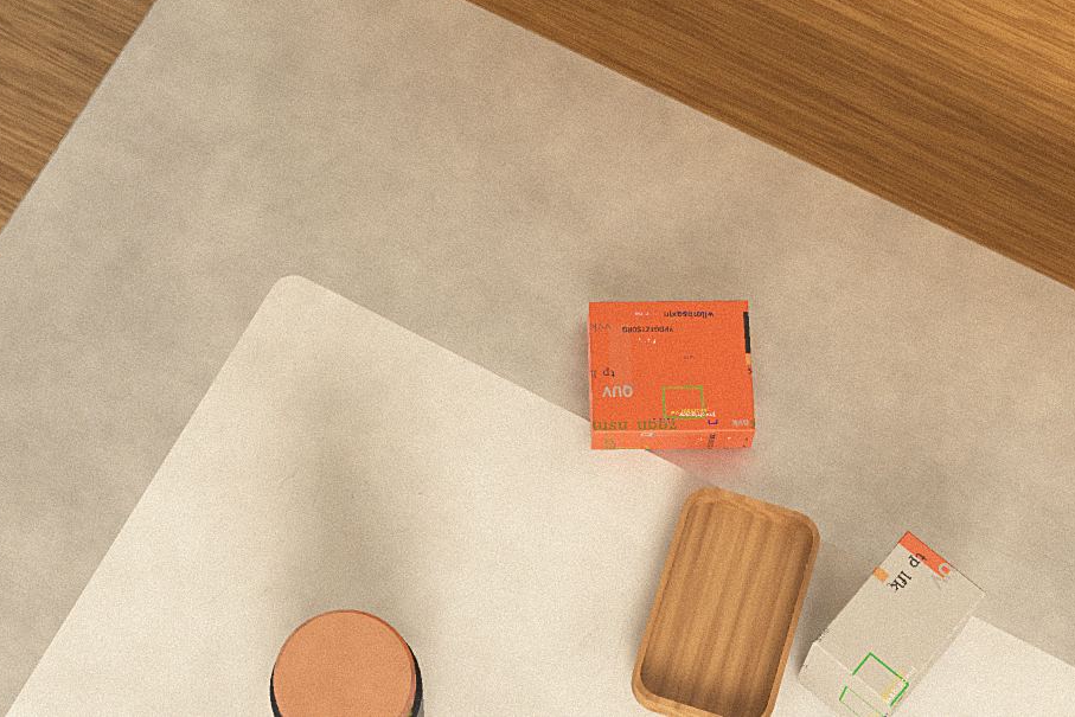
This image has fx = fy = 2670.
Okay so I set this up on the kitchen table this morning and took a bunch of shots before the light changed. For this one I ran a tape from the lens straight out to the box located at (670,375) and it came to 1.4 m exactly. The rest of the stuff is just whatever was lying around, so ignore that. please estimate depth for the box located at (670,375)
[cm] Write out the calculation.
Distance from the camera = 140.0 cm (your figure)
Answer: 140.0 cm
